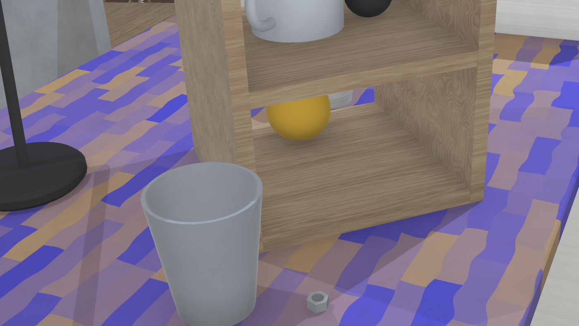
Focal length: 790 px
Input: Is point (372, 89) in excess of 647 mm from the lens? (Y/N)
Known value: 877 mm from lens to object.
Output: Y
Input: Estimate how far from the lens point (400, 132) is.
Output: Roughly 752 mm
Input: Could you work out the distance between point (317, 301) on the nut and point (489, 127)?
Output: Roughly 323 mm
